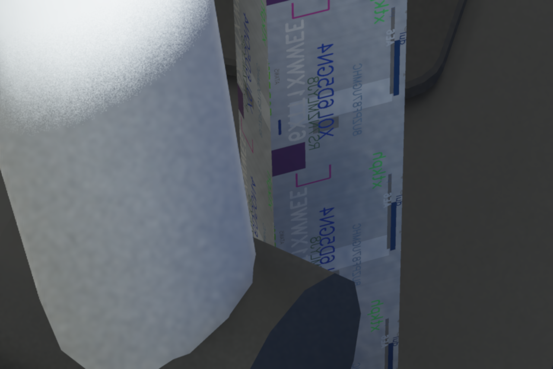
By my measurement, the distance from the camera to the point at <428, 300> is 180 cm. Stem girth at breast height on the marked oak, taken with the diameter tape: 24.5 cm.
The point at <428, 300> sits 180 cm from the camera.
